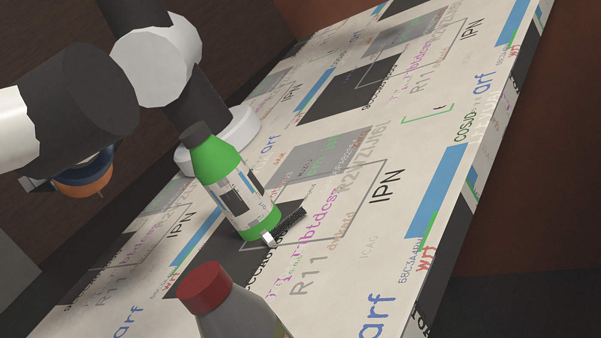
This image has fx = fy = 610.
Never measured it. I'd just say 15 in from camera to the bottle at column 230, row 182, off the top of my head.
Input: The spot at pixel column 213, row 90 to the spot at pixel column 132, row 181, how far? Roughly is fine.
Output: 124 in
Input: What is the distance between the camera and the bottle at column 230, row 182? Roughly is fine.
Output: 24 in
